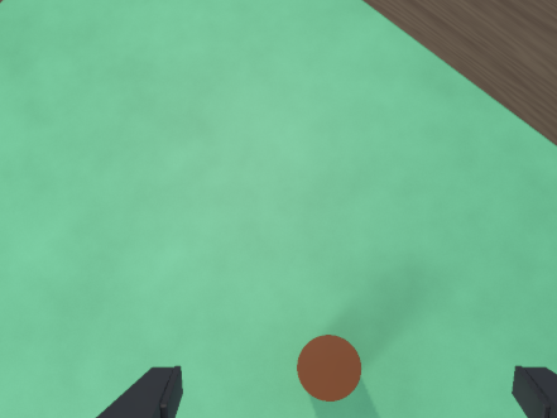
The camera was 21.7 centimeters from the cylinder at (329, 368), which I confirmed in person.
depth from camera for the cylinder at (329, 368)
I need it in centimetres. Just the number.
21.7
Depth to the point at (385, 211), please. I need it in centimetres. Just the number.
28.2
